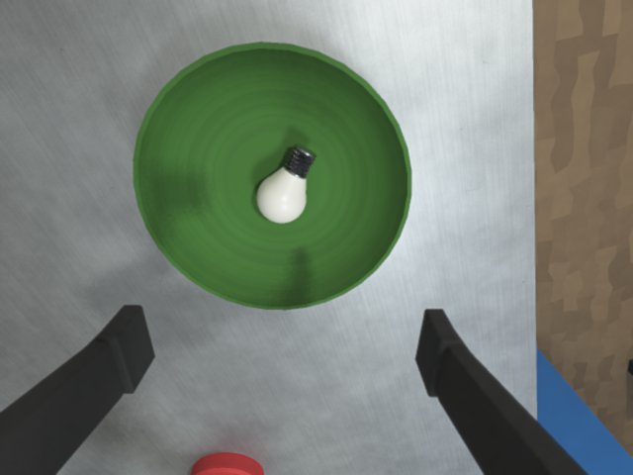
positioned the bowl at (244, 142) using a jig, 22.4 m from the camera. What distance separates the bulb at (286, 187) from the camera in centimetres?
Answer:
20.9 centimeters
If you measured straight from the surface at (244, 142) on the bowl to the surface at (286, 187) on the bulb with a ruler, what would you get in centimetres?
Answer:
4.7 centimeters
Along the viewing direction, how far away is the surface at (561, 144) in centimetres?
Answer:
94.1 centimeters
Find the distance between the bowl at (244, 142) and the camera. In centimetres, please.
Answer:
It looks closer to 22.4 centimeters, so I'd double-check that 22.4 m.
